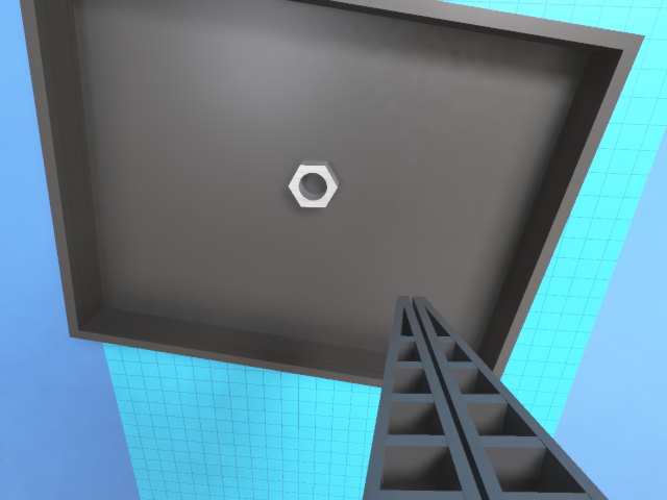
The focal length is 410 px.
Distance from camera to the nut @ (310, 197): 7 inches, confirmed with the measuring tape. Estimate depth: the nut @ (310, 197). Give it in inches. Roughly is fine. 7 inches.
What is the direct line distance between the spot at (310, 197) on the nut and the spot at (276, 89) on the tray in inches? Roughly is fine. 2 inches.
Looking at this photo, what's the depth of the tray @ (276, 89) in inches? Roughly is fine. 7 inches.
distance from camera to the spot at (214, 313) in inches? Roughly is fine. 8 inches.
